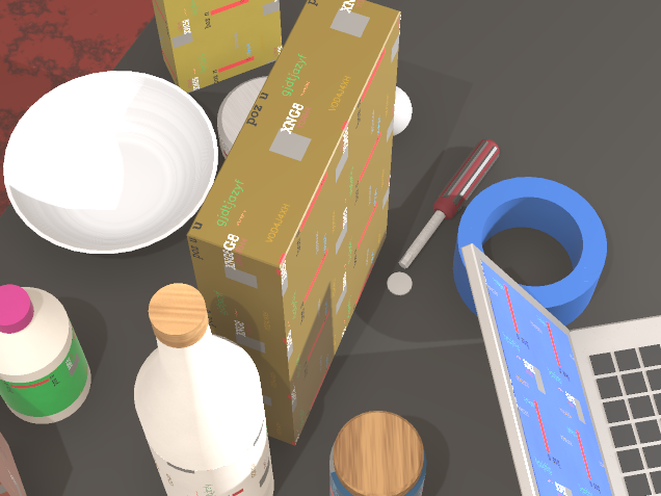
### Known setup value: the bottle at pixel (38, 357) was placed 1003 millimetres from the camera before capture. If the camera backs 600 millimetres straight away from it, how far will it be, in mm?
1603 millimetres

